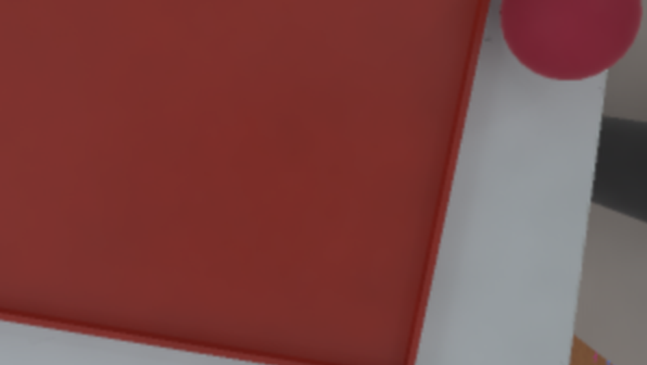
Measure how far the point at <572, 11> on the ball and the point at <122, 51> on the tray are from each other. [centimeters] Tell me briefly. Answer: 17.7 cm or so.
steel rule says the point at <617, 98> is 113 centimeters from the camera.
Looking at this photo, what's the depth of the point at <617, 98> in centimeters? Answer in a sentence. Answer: That's given as 113 cm.
